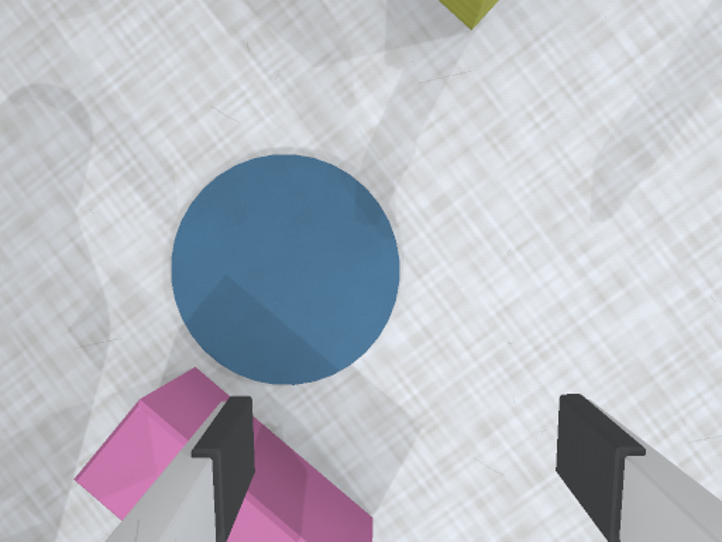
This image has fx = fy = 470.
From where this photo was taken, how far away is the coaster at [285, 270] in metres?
0.183 m.
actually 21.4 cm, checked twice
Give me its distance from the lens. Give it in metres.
0.214 m.
